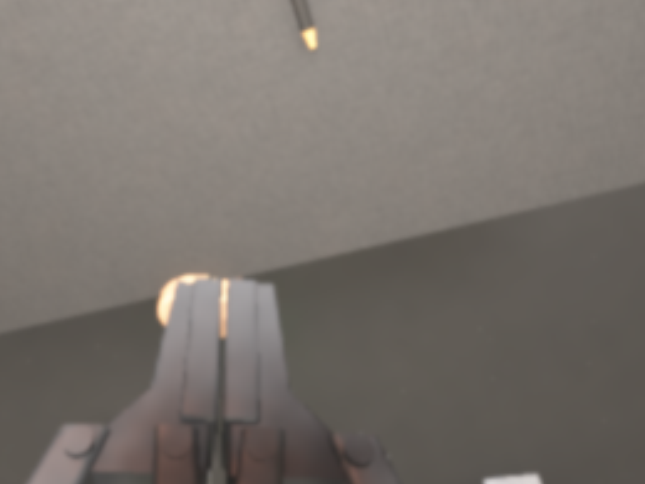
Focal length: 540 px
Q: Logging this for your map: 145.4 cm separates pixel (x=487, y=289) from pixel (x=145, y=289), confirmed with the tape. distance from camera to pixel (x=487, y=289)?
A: 180 cm
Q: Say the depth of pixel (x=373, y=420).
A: 239.1 cm
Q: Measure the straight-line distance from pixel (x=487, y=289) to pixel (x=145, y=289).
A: 145.4 cm
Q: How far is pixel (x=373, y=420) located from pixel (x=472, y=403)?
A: 39.1 cm
